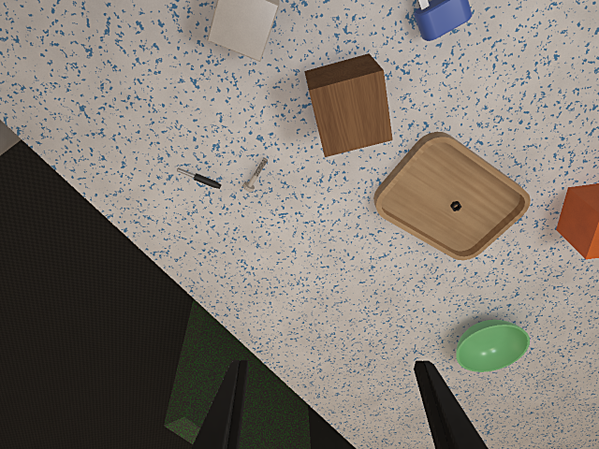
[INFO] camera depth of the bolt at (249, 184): 414 mm
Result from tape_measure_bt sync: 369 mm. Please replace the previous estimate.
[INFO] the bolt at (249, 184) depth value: 369 mm
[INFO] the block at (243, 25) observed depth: 268 mm
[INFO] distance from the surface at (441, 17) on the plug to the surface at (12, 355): 1941 mm
